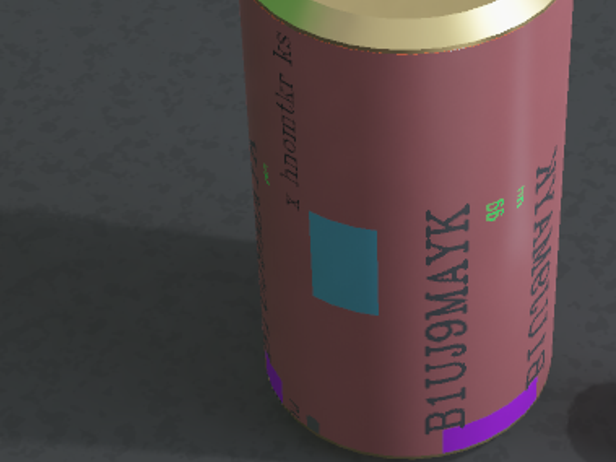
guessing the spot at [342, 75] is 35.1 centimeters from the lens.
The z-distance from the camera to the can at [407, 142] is 40 centimeters.
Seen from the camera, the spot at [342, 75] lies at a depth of 39.2 centimeters.
